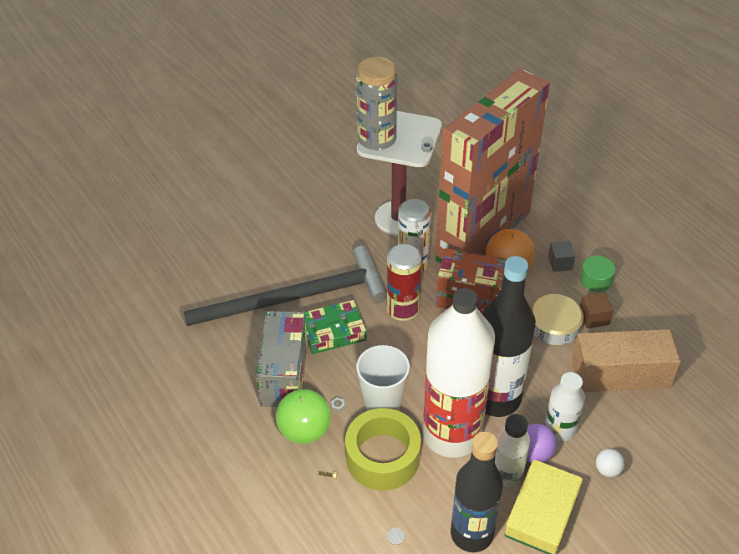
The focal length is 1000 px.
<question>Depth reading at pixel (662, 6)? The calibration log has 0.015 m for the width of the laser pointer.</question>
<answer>2.22 m.</answer>
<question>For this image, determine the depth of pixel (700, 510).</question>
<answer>1.4 m.</answer>
